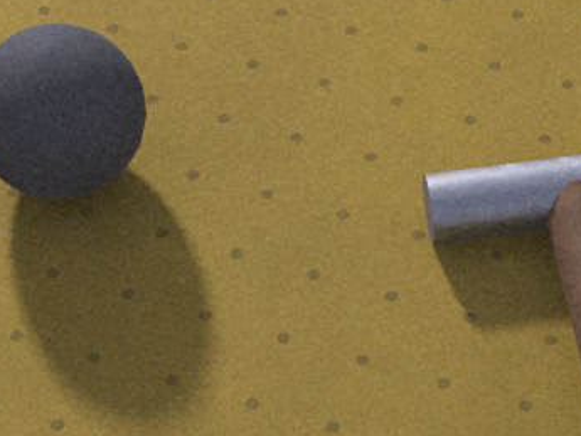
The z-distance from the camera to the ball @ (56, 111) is 84.1 cm.
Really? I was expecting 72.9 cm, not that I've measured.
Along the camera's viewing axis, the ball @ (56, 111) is 84.1 cm out.
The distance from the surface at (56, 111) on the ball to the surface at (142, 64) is 9.9 cm.
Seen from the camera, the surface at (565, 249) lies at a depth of 83.7 cm.
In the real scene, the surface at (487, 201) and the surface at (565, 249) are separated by 3.5 cm, point to point.
